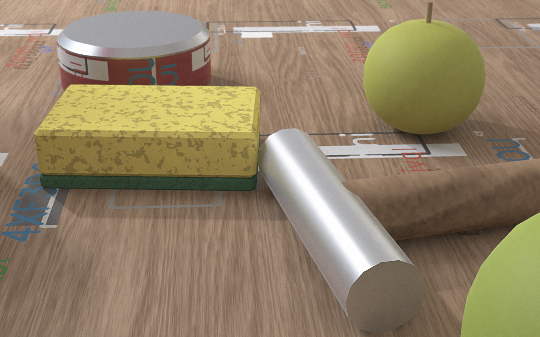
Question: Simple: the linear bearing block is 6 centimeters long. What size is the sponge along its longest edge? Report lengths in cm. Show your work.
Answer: Distance: about 34.3 cm
Endpoints: (34, 135), (260, 139)
Apparent size = sqrt((260 - 34)^2 + (139 - 135)^2) = 226 px
Focal length: about 810 px
Real size = distance * apparent size / focal length = 34.3 * 226 / 810 = 9.6 cm
